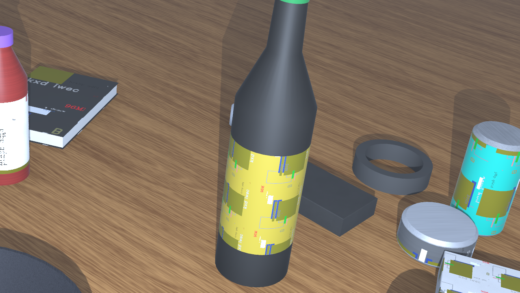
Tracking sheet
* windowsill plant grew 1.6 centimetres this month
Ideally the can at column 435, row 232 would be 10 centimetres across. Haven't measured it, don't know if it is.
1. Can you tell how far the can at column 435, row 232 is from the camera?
~80 centimetres
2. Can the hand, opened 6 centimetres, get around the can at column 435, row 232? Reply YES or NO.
NO
